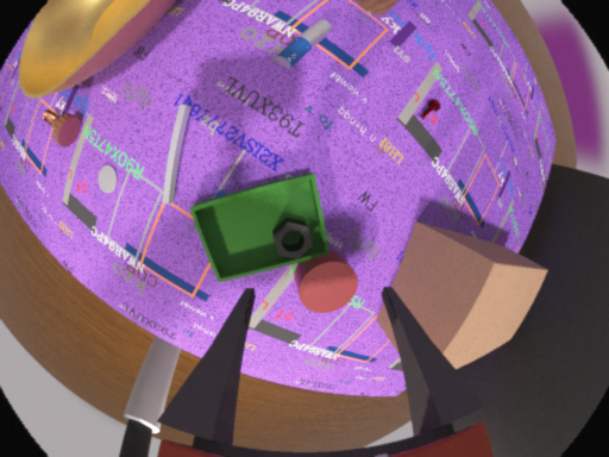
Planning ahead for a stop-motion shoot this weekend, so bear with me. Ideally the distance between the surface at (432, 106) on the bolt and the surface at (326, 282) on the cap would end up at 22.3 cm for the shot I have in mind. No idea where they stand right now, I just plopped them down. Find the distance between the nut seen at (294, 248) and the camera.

Approximately 16 cm

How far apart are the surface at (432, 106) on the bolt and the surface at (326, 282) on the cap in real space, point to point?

Approximately 17.9 cm

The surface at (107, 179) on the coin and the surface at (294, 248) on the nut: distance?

Approximately 17.1 cm

